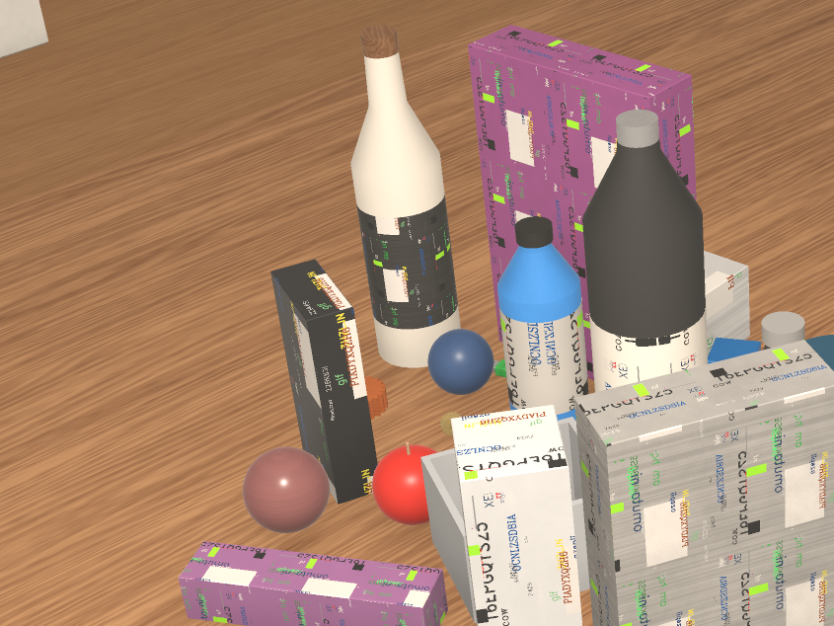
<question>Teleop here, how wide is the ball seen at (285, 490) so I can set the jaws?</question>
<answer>0.2 ft</answer>
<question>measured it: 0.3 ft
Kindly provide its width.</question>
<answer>0.3 ft</answer>
